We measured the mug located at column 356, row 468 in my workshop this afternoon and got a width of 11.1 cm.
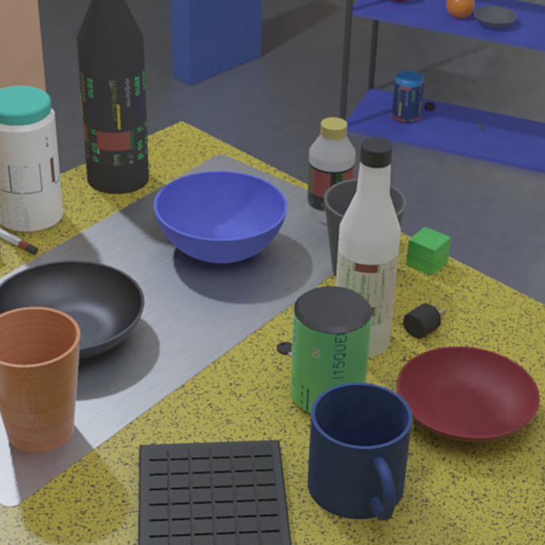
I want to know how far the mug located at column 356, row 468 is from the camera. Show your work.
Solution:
Real span ≈ 11.1 cm (from the question)
Edge pixels: (309, 446), (407, 455)
Span in pixels = √((407 - 309)² + (455 - 446)²) = 98 px
Focal length ≈ 1290 px
Distance = focal length · real span / span in pixels = 1290 · 11.1 / 98 = 146.1 cm
